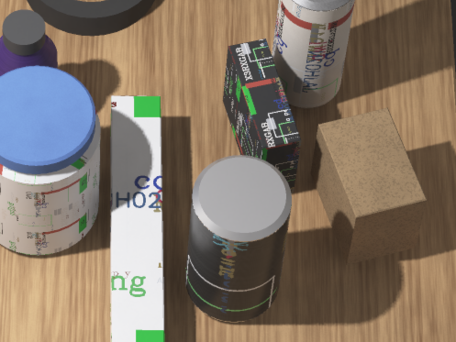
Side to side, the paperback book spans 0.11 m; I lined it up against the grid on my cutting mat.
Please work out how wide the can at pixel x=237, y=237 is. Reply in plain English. The physical width of the can at pixel x=237, y=237 comes out to 0.06 m.
